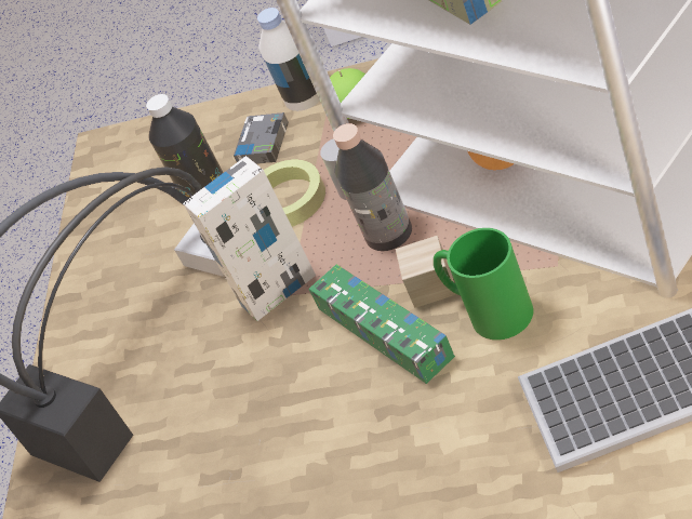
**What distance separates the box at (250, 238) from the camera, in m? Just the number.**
1.73

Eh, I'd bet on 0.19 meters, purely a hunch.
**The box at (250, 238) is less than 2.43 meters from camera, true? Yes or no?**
Yes

